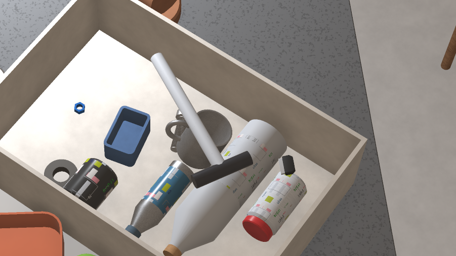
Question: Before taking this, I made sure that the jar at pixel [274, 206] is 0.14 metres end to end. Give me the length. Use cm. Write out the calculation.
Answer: Real span = 14.0 cm, as given
No estimate is needed, so the answer is 14.0 cm.
